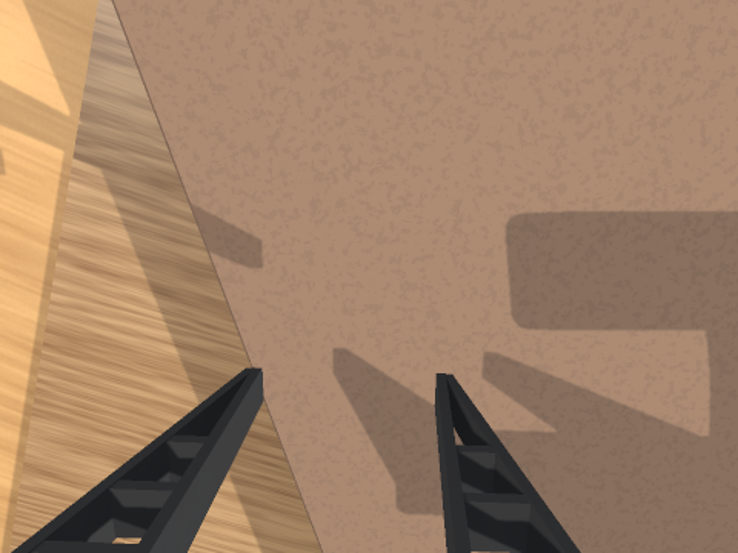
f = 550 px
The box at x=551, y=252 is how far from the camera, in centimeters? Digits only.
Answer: 12.6
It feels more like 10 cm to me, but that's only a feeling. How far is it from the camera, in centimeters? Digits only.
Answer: 12.6
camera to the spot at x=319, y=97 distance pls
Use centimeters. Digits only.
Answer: 11.9
